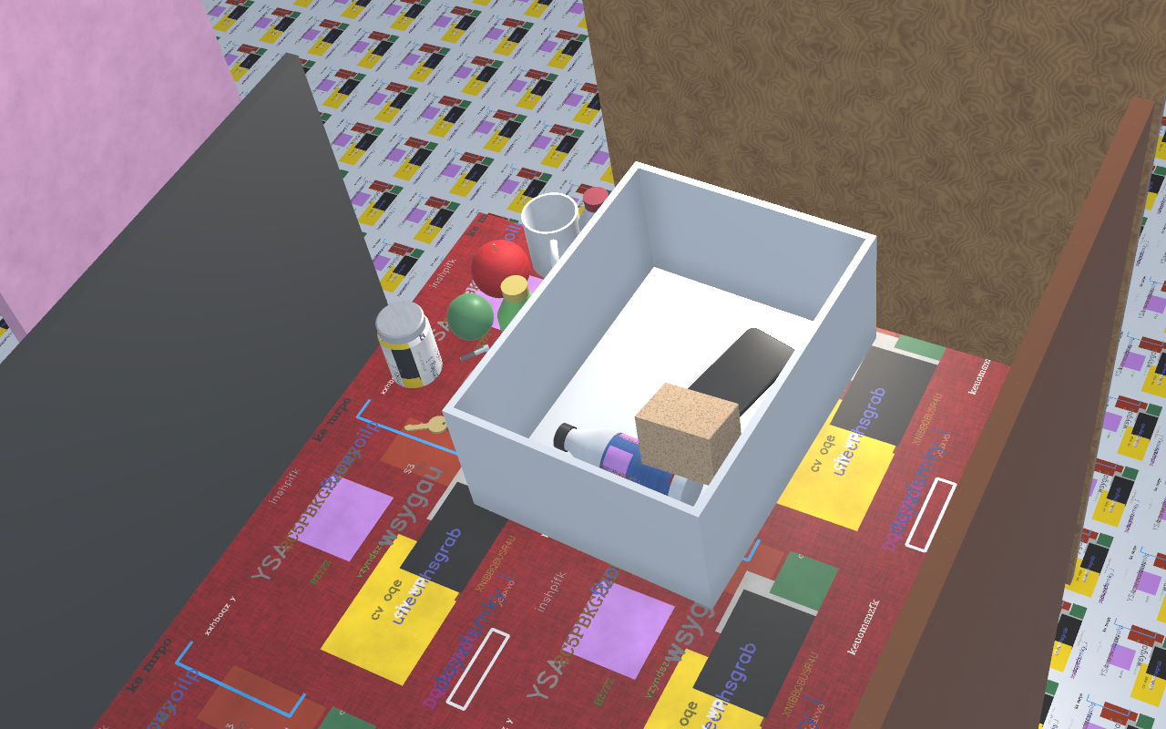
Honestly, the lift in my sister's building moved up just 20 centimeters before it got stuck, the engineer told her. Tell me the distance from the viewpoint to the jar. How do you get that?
Physical size ≈ 10.5 cm
Edges: (394, 302), (422, 385)
Size in the image = √((422 - 394)² + (385 - 302)²) = 88 px
Focal length ≈ 1540 px
Depth = focal length · physical size / size in the image = 1540 · 10.5 / 88 = 183.8 cm
